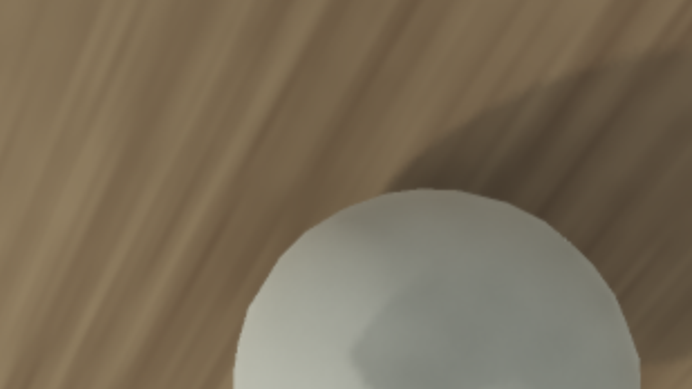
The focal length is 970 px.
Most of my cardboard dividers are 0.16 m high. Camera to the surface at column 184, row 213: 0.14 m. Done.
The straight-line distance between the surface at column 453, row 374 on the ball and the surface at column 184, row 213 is 0.06 m.
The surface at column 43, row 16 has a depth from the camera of 0.13 m.
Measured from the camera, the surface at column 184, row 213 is 0.14 m away.
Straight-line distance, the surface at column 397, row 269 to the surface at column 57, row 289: 0.07 m.
